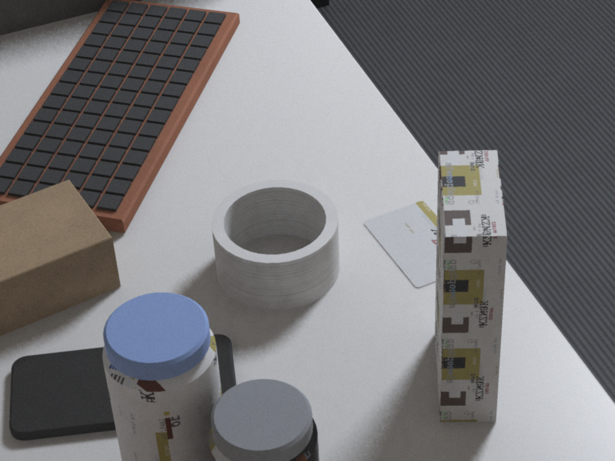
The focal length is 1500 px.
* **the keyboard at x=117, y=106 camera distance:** 50.3 in
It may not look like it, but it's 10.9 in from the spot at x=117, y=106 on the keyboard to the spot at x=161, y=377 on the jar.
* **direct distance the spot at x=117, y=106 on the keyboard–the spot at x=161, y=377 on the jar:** 10.9 in
